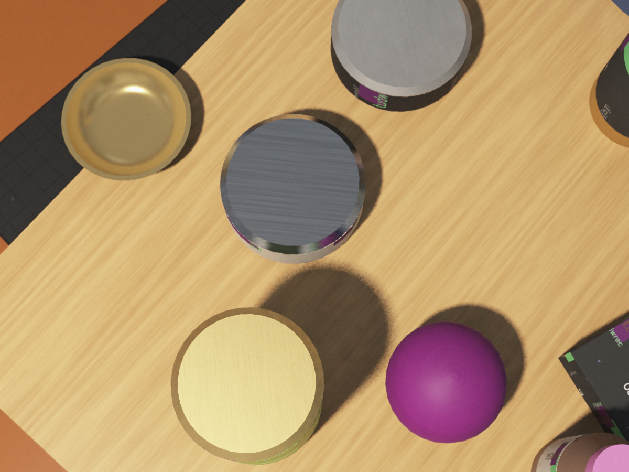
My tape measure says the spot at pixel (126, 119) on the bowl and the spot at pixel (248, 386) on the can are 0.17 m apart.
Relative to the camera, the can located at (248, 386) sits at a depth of 0.373 m.
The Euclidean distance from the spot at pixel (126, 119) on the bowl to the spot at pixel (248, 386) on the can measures 0.17 m.
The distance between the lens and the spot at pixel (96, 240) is 0.473 m.
